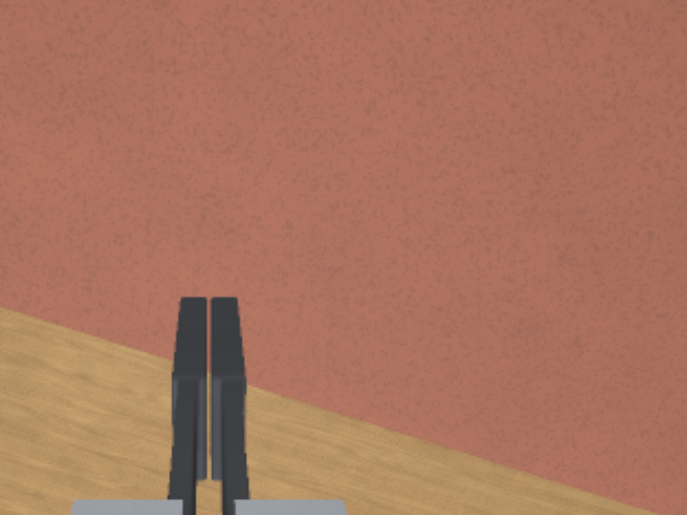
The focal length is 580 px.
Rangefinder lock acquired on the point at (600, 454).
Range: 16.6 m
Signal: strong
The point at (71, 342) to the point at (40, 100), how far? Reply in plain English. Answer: approx 38.6 inches
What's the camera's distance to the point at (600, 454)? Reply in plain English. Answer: 16.6 m can't be right. It looks like about 16.6 inches.
